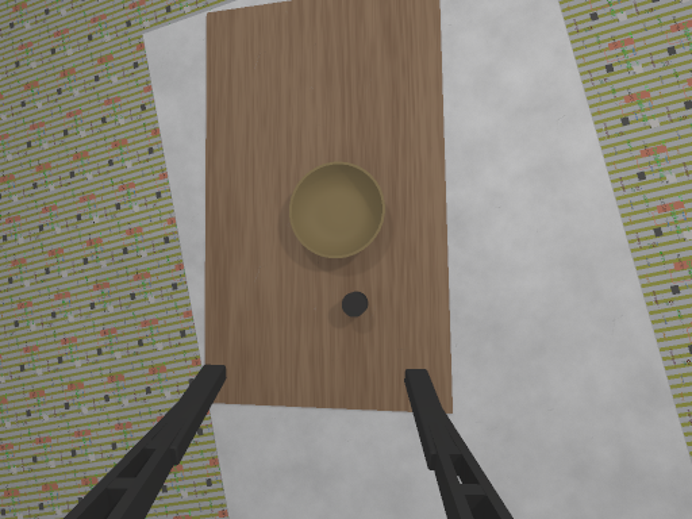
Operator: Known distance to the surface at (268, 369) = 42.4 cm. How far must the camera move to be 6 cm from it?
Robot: 36.4 cm
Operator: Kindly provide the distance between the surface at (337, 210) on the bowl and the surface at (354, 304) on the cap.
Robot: 11.7 cm
